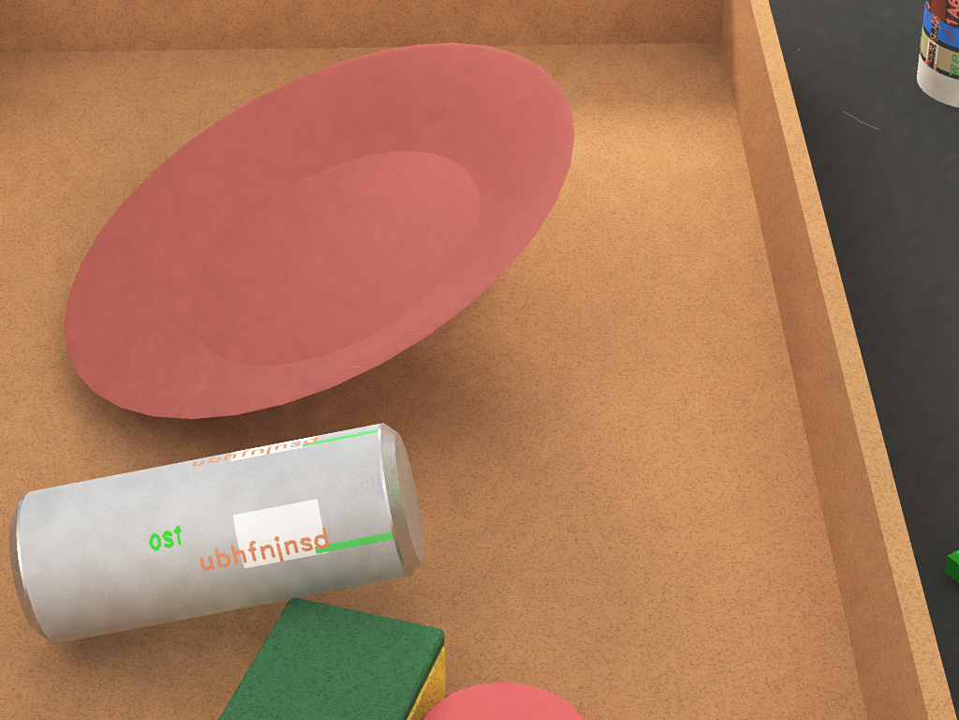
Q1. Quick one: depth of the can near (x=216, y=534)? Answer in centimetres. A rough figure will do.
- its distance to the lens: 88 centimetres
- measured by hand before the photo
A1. 88 centimetres.

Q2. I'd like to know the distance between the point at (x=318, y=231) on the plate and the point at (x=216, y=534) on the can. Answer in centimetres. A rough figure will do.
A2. Roughly 28 centimetres.

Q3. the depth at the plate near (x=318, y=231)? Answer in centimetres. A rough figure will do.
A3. Roughly 112 centimetres.

